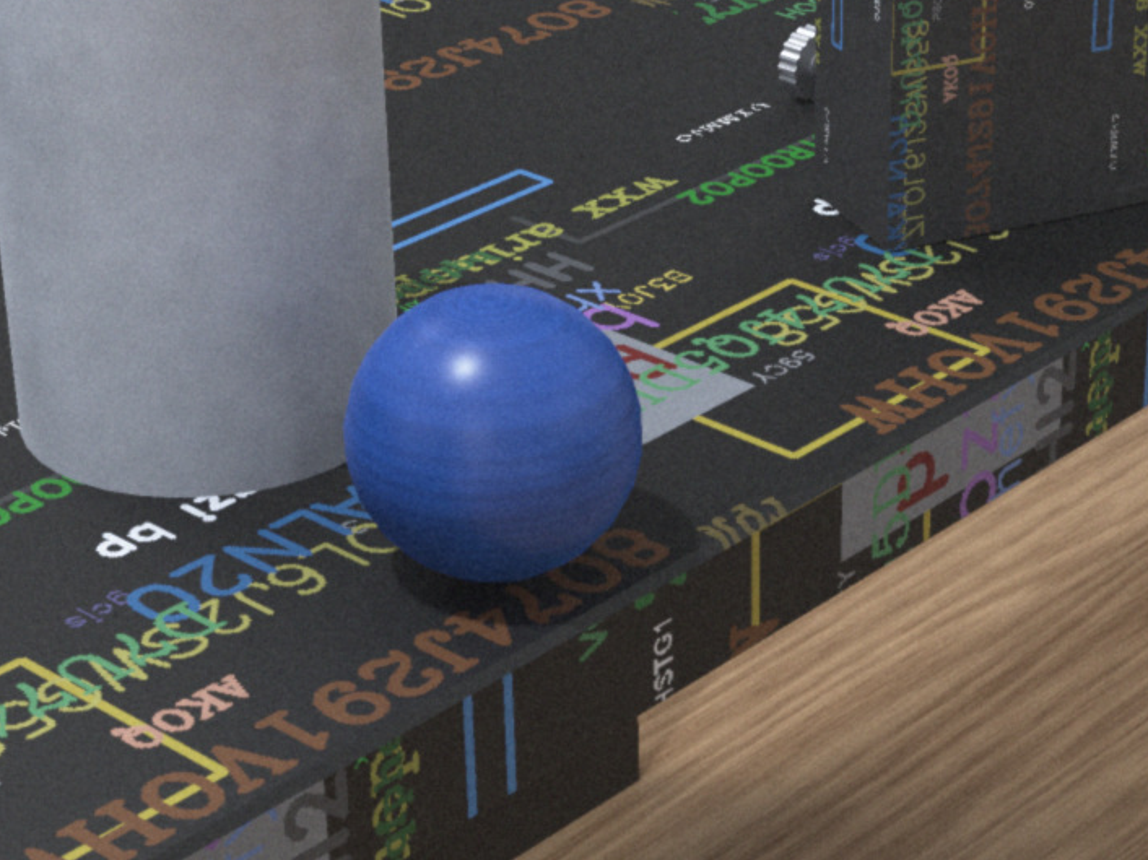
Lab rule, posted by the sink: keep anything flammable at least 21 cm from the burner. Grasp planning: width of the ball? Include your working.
Distance from the camera ~ 58.6 cm
Endpoints: (343, 433), (641, 433)
Span in pixels = 641 - 343 = 298 px
Focal length ~ 3140 px
Actual span = distance from the camera * span in pixels / focal length = 58.6 * 298 / 3140 = 5.6 cm
